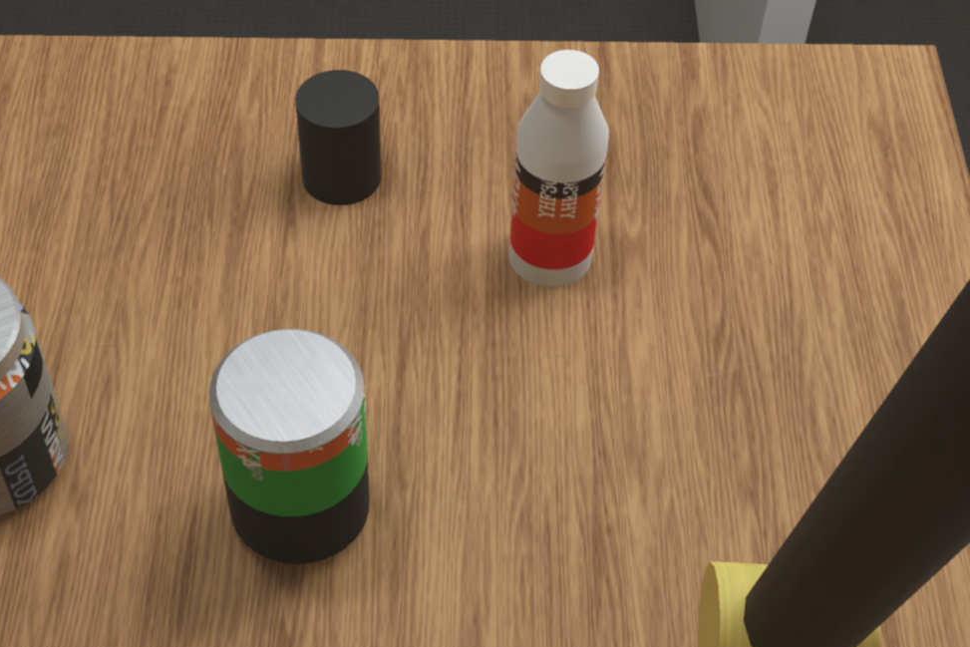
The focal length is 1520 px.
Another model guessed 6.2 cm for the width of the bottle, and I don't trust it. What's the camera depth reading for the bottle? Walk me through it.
Physical span ≈ 4.8 cm
Edges: (515, 162), (603, 173)
Apparent span = √((603 - 515)² + (173 - 162)²) = 89 px
Depth = focal length × physical span / apparent span = 1520 × 4.8 / 89 = 82.0 cm
